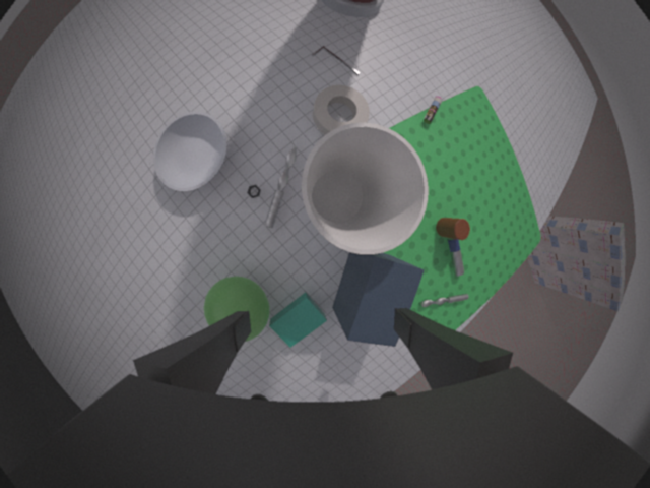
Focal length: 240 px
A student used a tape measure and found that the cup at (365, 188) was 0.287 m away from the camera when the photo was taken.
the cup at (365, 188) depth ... 0.287 m
